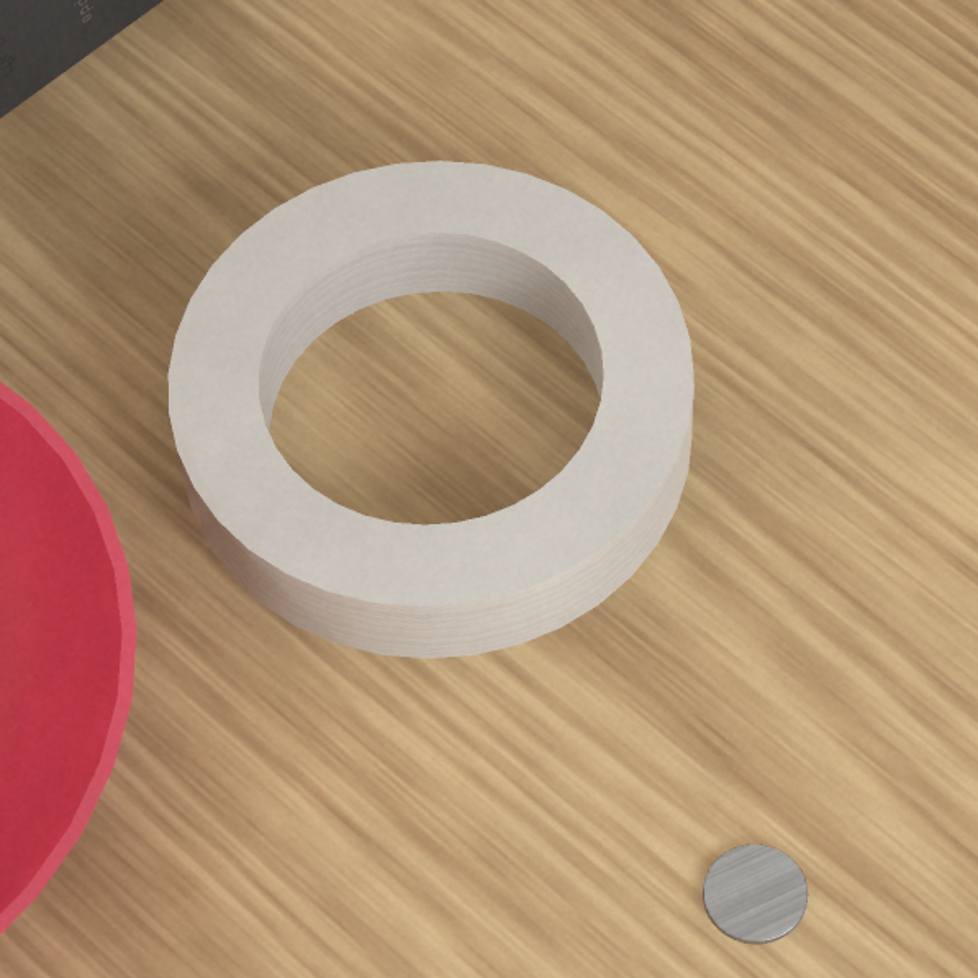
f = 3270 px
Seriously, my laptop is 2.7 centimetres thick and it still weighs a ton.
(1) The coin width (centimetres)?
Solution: approximately 2.2 centimetres
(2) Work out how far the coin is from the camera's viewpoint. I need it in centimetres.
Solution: approximately 68.1 centimetres
